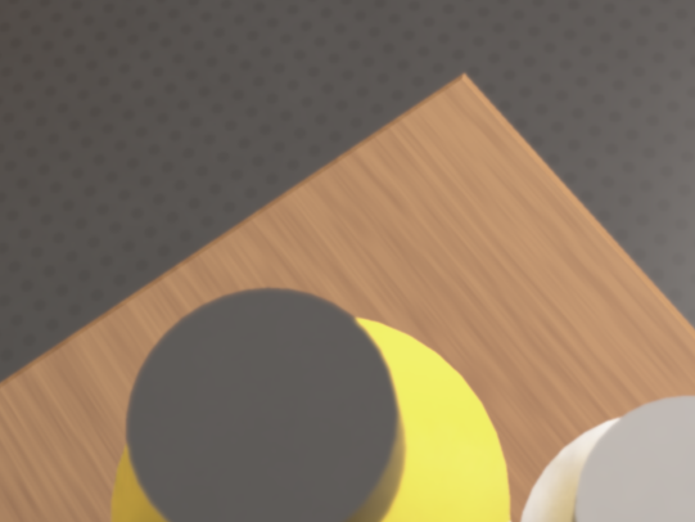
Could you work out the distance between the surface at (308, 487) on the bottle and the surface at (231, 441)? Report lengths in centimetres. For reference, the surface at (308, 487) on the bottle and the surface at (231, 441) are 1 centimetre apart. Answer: 1 centimetre
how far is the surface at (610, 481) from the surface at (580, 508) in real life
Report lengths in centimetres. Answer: 0.5 centimetres
